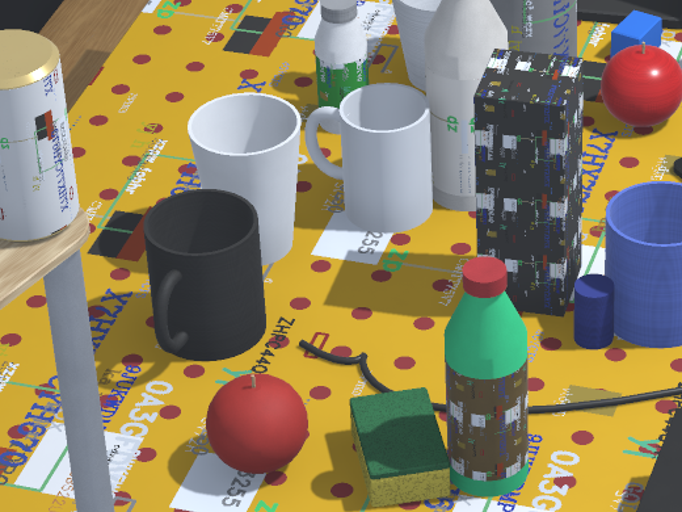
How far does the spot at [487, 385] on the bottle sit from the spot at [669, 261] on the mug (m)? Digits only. 0.22
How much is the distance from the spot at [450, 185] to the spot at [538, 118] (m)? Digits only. 0.22
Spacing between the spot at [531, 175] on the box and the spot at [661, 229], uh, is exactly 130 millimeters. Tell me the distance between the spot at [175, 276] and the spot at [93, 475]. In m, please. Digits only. 0.21
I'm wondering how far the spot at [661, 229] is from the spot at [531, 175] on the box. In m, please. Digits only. 0.13
